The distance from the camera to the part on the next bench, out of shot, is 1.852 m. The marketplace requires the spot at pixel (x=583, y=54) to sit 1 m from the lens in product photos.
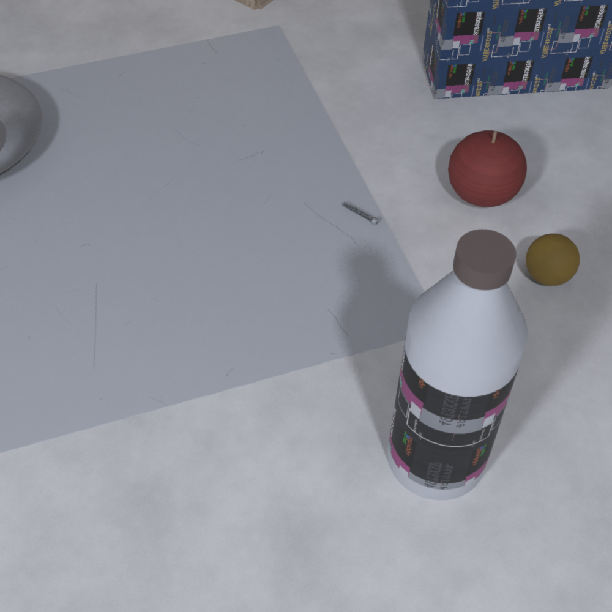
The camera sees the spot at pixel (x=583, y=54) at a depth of 0.853 m.
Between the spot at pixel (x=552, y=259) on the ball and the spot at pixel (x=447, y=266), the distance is 0.083 m.
